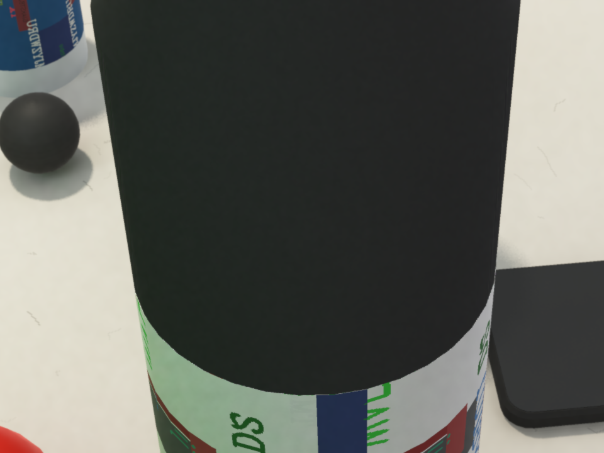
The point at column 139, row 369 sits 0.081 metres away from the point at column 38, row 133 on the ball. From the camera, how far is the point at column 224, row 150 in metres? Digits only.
0.201
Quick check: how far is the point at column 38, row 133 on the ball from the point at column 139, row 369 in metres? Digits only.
0.081
